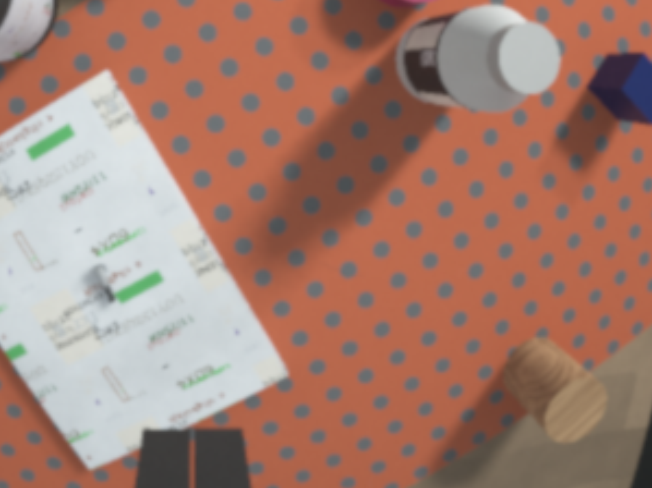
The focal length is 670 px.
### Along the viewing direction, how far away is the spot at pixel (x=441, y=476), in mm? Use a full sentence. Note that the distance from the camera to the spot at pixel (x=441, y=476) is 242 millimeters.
Seen from the camera, the spot at pixel (x=441, y=476) lies at a depth of 242 millimeters.

